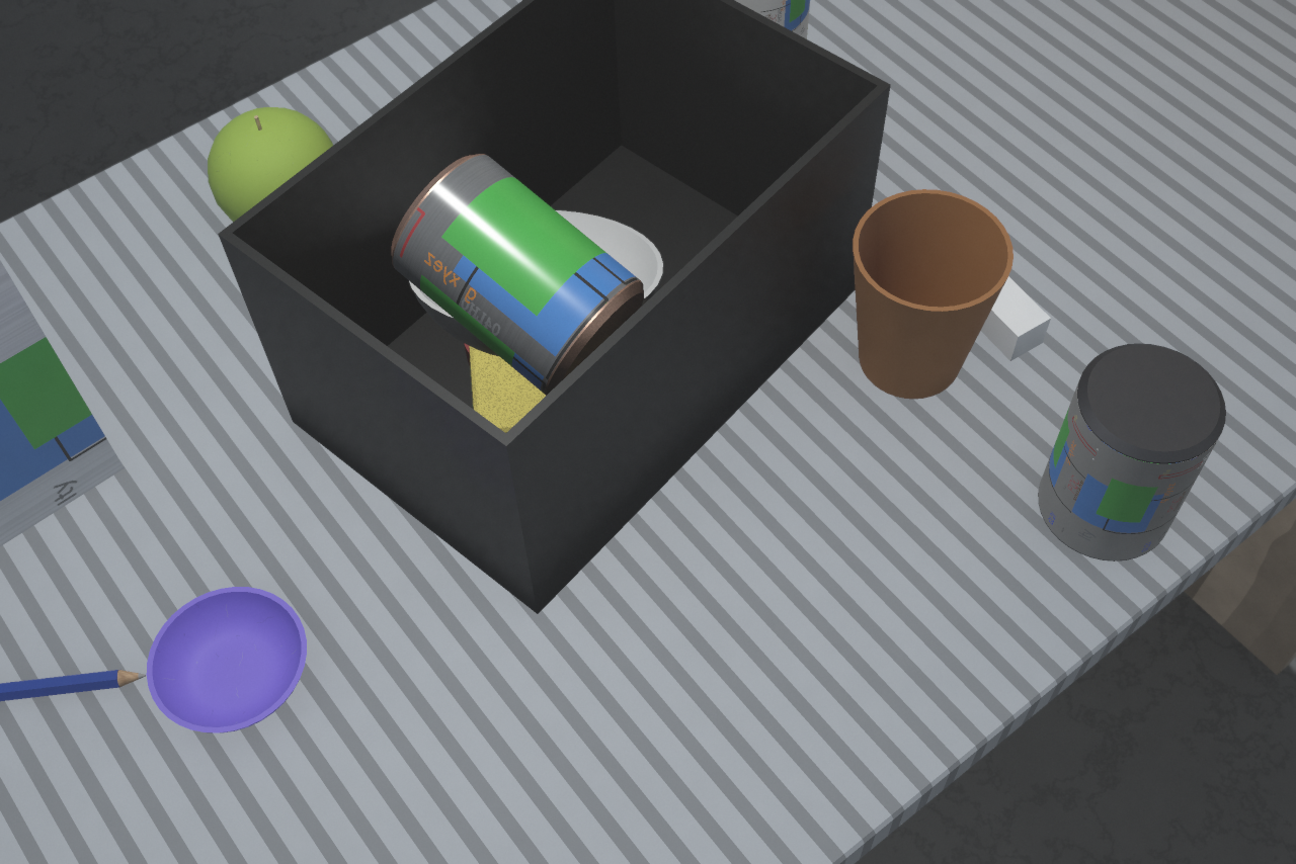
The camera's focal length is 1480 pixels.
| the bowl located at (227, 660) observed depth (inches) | 31.3 |
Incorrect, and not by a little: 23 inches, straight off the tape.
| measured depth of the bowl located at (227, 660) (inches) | 23 |
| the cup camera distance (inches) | 25.5 |
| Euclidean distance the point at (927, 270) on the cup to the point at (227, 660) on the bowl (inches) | 13.3 |
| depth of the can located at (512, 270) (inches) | 20.4 |
